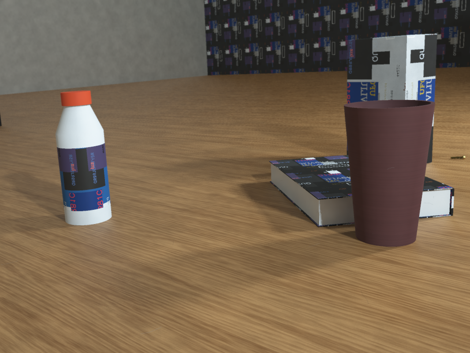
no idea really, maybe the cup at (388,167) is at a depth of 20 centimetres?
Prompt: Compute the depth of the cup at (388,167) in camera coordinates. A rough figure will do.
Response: About 41 centimetres from the camera.

